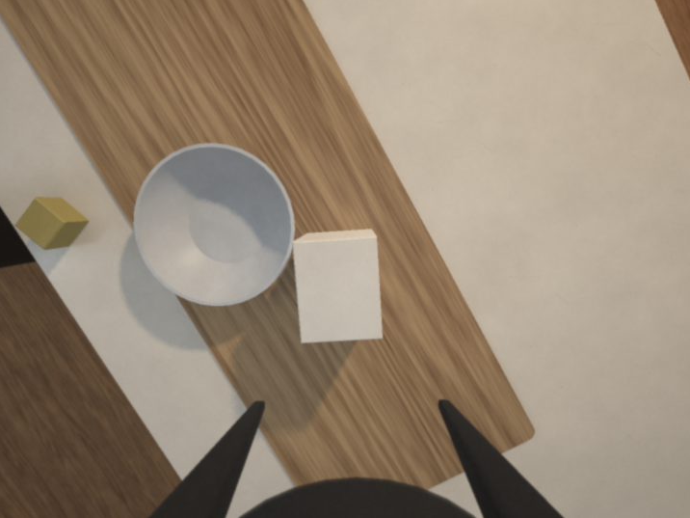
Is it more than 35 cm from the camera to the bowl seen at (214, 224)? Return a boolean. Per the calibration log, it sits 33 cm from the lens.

False

